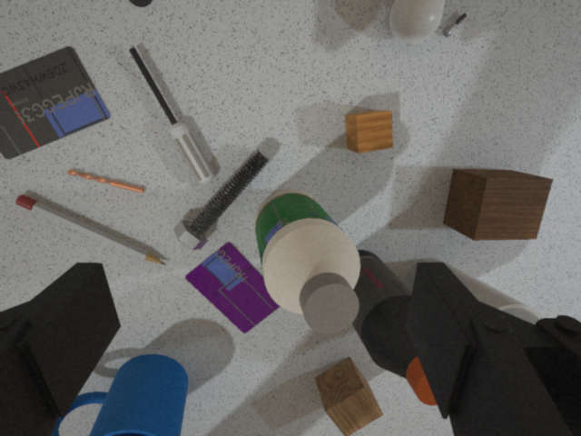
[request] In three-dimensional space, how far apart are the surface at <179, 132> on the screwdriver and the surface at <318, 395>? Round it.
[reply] My estimate is 0.31 m.
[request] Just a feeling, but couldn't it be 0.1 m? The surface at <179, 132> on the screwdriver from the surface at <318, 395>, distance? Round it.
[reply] Close to 0.31 m.
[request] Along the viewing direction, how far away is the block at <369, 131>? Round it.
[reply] Depth: 0.27 m.
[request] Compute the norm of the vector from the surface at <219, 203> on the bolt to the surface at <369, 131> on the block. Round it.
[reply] Looks like 0.13 m.
